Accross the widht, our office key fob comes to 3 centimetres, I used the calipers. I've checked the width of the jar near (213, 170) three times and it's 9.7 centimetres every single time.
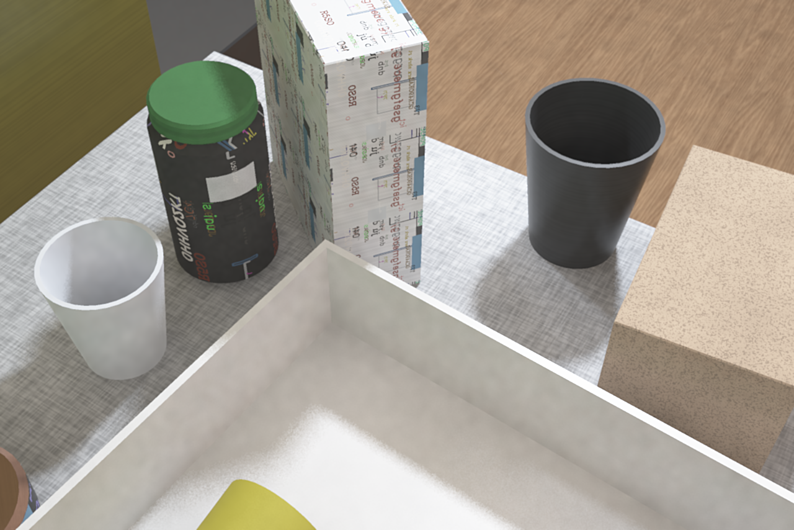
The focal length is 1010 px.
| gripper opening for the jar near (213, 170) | 9.7 centimetres |
